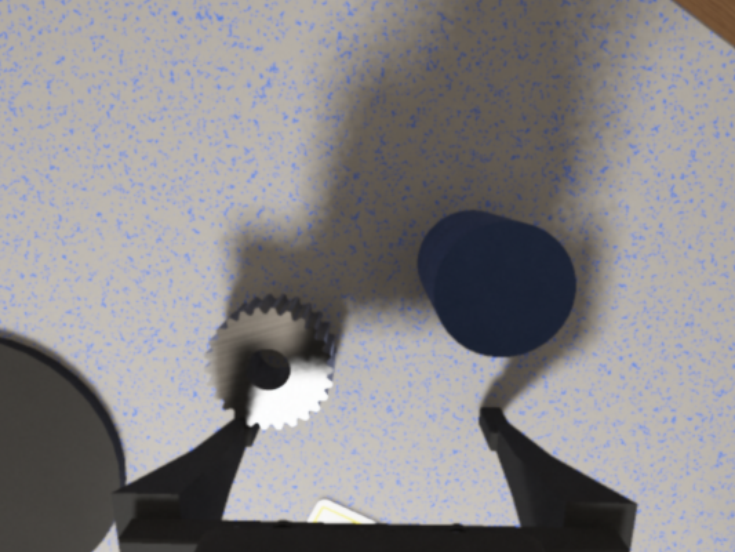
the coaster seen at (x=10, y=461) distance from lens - 5.8 inches
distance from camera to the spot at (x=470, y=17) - 4.6 inches
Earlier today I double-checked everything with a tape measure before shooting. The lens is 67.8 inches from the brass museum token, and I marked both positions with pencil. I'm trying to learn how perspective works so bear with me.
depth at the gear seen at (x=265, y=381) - 5.2 inches
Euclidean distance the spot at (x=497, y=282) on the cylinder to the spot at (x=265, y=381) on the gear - 3.1 inches
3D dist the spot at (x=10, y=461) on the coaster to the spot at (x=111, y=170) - 4.4 inches
